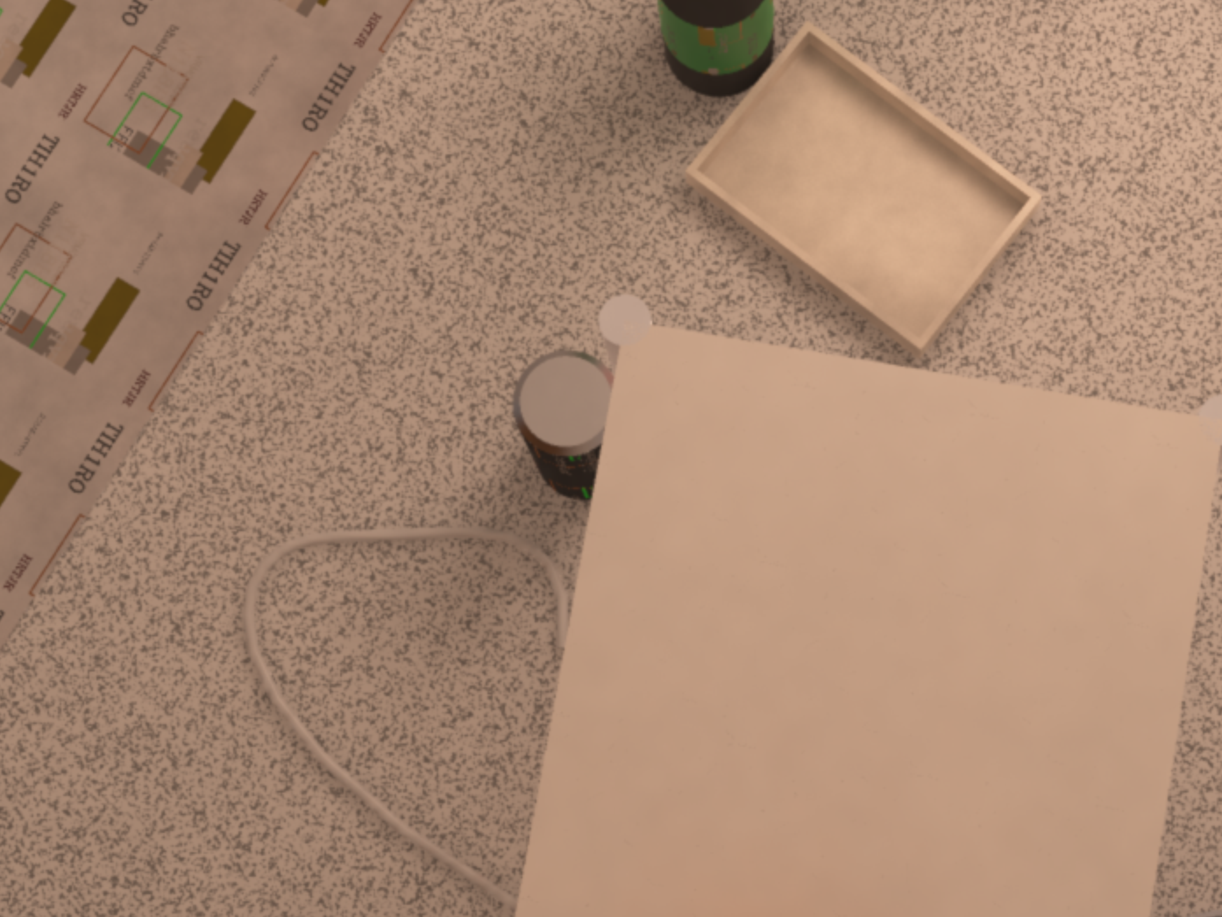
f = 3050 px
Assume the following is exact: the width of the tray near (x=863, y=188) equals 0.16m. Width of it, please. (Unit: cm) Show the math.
Physical size ≈ 16.0 cm (your figure)
So the width is 16.0 cm.
